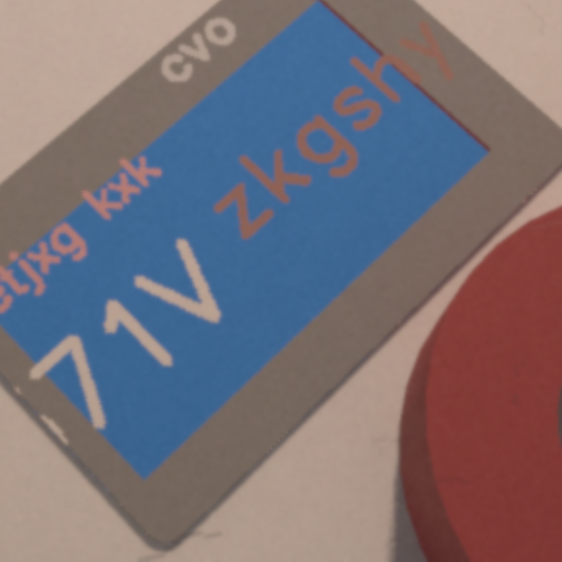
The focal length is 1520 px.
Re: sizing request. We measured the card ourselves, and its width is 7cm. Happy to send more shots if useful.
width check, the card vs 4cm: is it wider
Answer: Yes.
